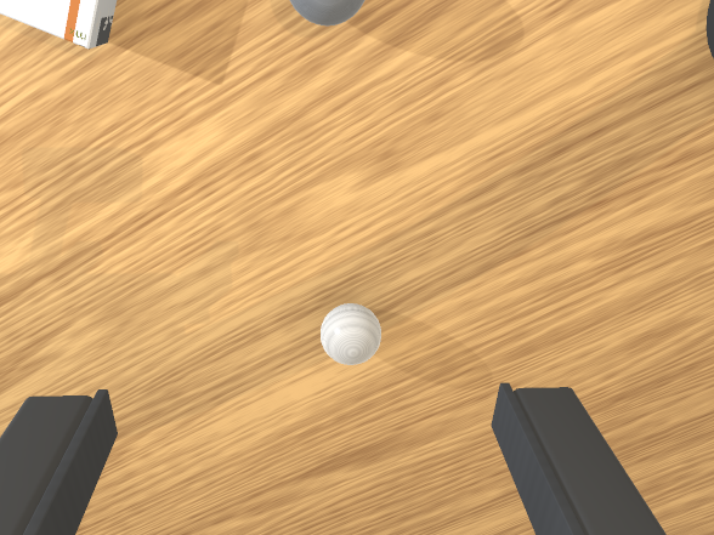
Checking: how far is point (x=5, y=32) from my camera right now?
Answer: approximately 10 inches
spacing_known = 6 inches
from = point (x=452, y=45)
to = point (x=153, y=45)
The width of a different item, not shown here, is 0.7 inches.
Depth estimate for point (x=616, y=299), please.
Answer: approximately 14 inches
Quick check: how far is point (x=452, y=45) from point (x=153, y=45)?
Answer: 6 inches
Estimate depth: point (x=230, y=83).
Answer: approximately 11 inches
